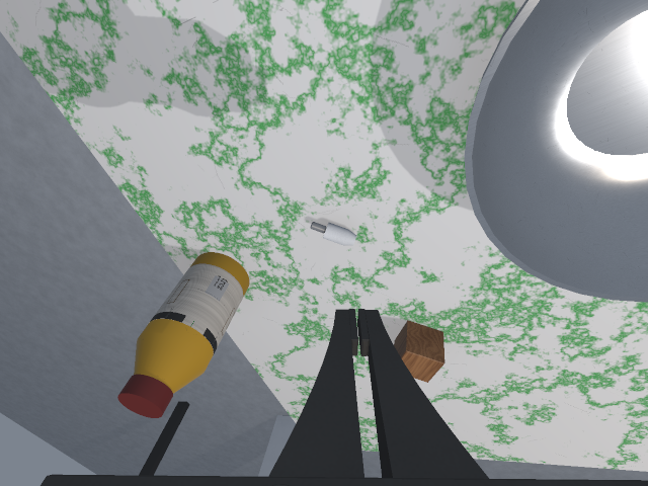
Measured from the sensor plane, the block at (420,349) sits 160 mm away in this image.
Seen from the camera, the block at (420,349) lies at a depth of 160 mm.
